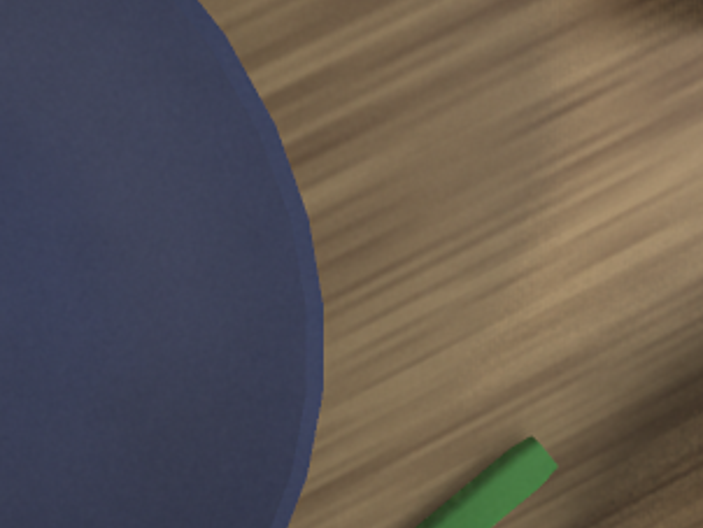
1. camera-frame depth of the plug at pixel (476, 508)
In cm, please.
Roughly 17.2 cm.
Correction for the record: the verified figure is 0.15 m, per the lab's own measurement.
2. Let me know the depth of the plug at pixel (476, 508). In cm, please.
The depth is 15 cm.
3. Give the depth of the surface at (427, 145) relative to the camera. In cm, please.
The camera is 14.3 cm from the surface at (427, 145).
